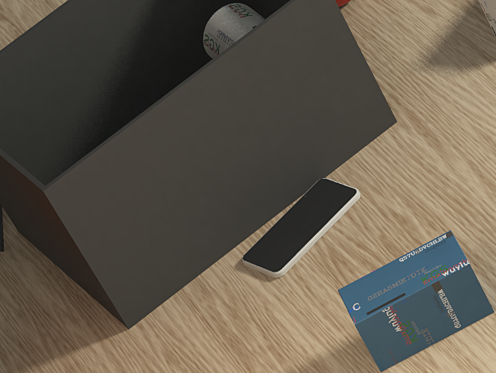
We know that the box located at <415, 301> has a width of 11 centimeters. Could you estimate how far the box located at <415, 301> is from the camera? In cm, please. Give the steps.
Physical size = 11.0 cm, as given
Endpoints: (358, 331), (473, 270)
Size in pixels = sqrt((473 - 358)^2 + (331 - 270)^2) = 130 px
Focal length ≈ 2980 px
Distance = focal length * physical size / size in pixels = 2980 * 11.0 / 130 = 252.2 cm
